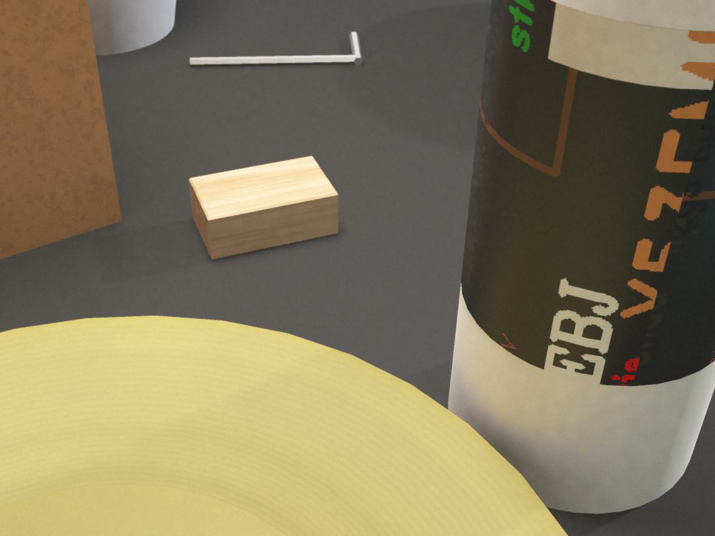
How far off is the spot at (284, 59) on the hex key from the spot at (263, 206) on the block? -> approximately 13 cm
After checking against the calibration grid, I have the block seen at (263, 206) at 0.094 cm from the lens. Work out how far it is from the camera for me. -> That 0.094 cm doesn't fit this picture. I'd estimate 28 cm.
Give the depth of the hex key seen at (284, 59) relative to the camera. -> approximately 39 cm
